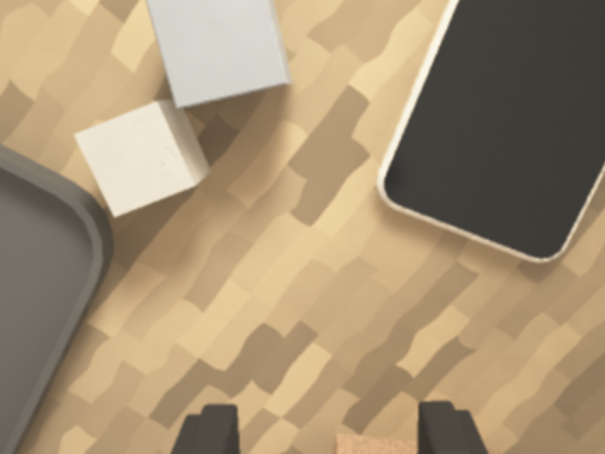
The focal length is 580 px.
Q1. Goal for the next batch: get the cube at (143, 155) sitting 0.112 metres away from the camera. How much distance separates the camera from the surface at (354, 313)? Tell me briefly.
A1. The camera sees the surface at (354, 313) at a depth of 0.232 metres.

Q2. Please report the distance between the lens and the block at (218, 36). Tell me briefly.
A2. The depth of the block at (218, 36) is 0.173 metres.

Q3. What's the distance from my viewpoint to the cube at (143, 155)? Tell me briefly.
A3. The distance from the camera to the cube at (143, 155) is 0.189 metres.

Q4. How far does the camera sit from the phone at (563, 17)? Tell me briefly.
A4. The camera is separated from the phone at (563, 17) by 0.194 metres.

